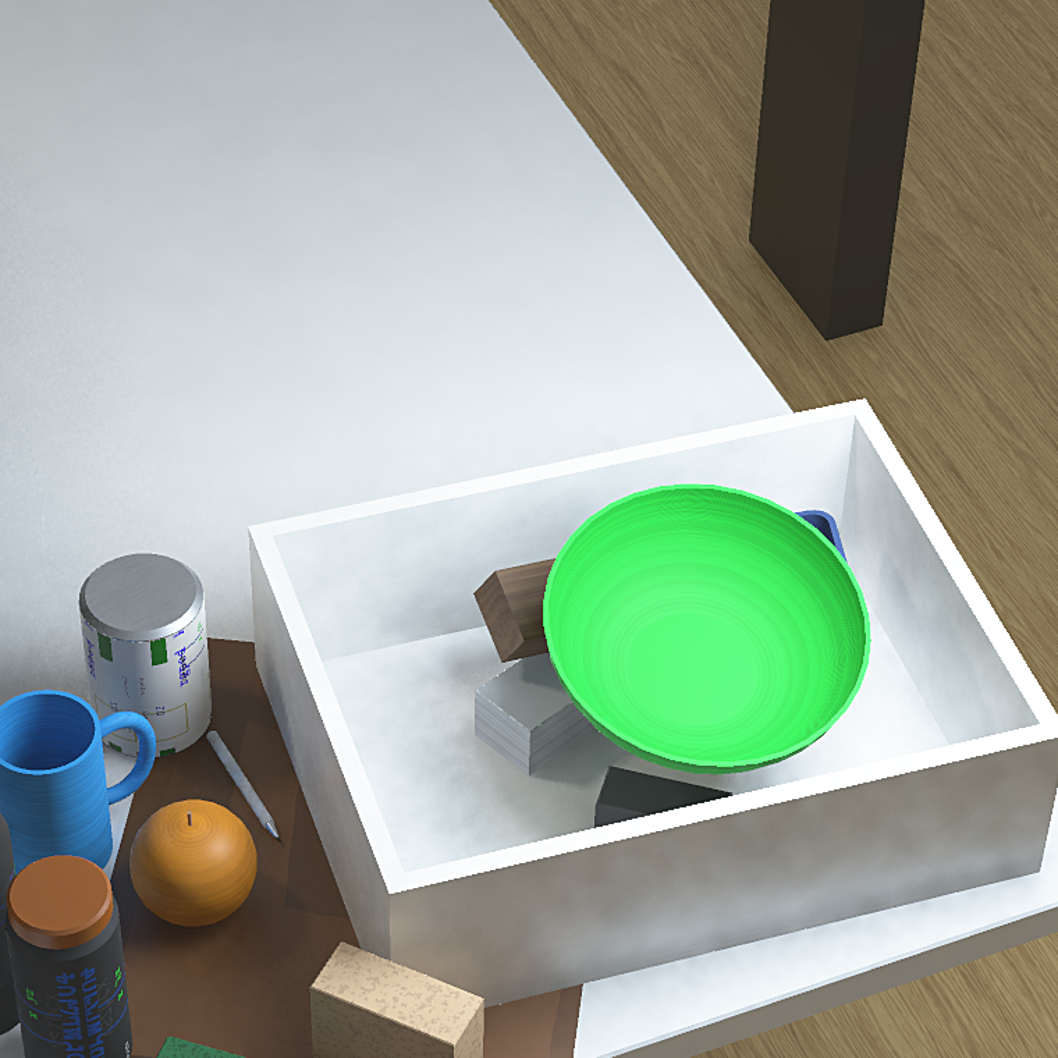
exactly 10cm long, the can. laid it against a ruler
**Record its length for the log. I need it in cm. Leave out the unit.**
10

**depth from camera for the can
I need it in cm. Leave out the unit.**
184

